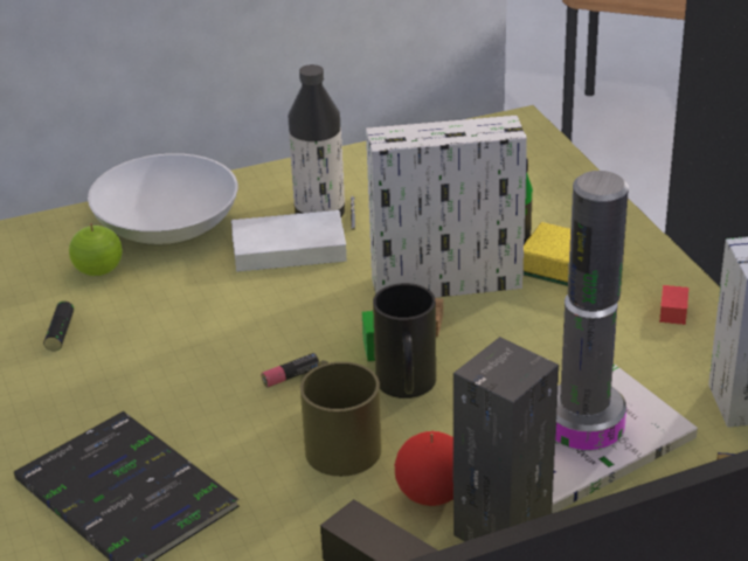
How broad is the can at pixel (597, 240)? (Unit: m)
0.05 m
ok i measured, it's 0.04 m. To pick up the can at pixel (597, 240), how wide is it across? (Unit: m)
0.04 m
